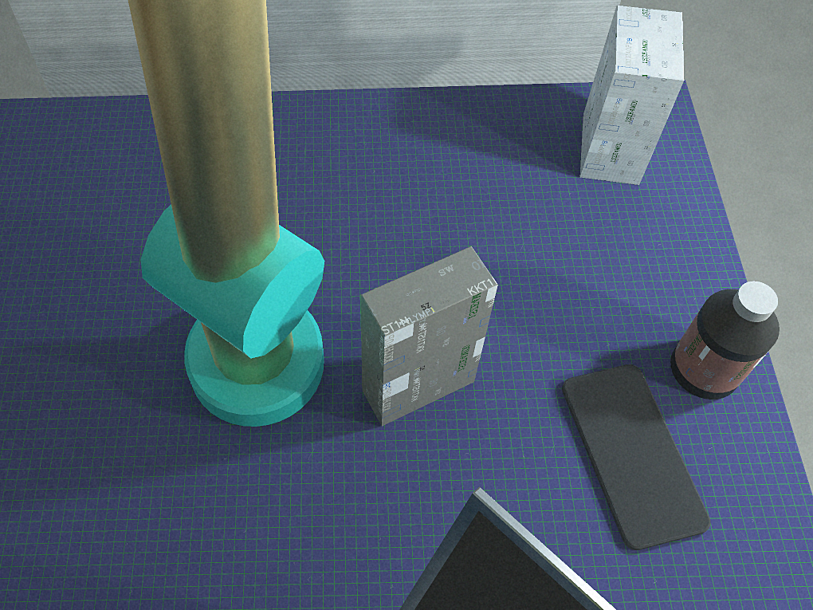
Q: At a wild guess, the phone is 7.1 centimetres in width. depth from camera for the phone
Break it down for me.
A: True size ≈ 7.6 cm
Endpoints: (594, 472), (673, 440)
Apparent size = sqrt((673 - 594)^2 + (472 - 440)^2) = 85 px
Focal length ≈ 880 px
Distance from the camera = focal length * true size / apparent size = 880 * 7.6 / 85 = 78.7 cm
